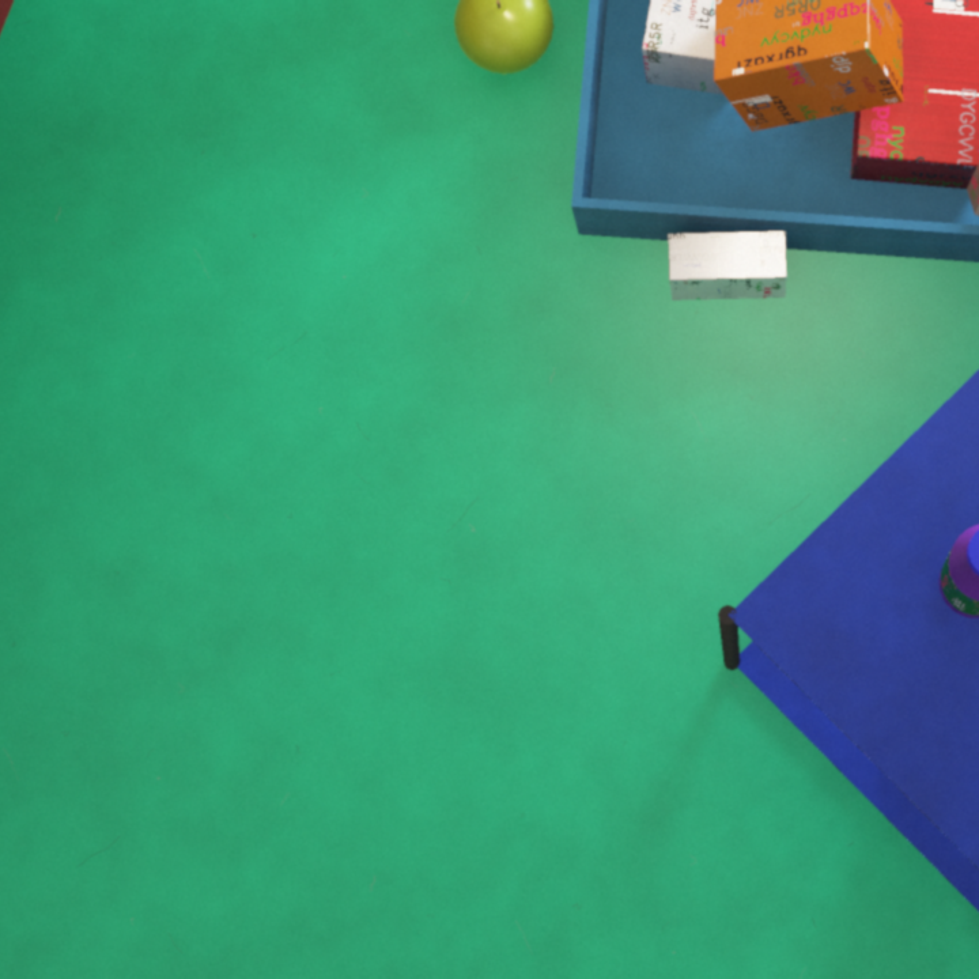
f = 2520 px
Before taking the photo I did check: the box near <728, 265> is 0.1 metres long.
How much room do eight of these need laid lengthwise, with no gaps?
0.8 metres.
